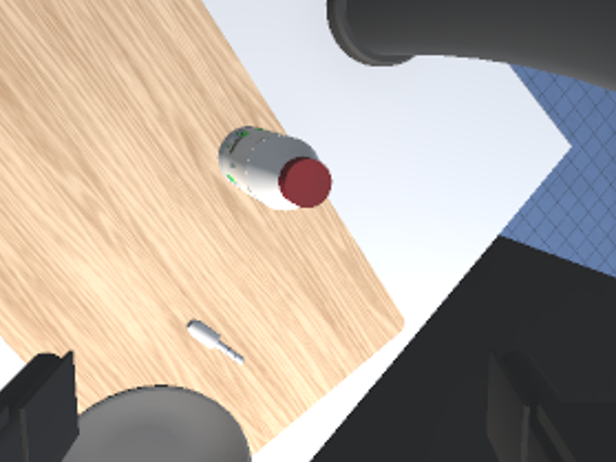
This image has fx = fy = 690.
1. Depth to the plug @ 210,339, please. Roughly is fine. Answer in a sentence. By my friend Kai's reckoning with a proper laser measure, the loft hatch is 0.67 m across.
The camera is separated from the plug @ 210,339 by 0.54 m.
